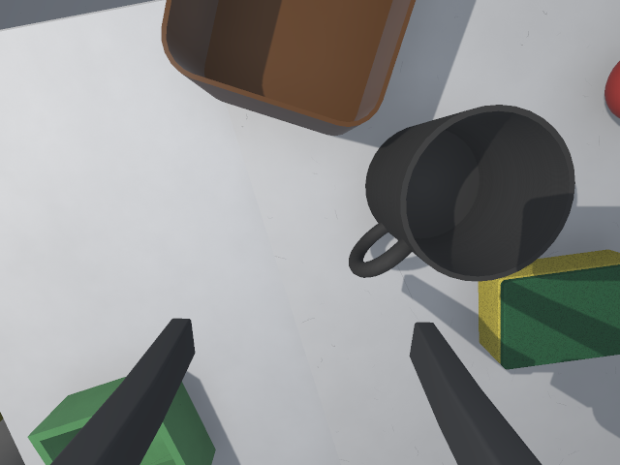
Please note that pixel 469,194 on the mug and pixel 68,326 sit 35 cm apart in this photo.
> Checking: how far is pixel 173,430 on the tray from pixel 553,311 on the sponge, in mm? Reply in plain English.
307 millimetres
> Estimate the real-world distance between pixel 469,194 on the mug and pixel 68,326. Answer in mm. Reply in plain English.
Straight line: 350 millimetres.
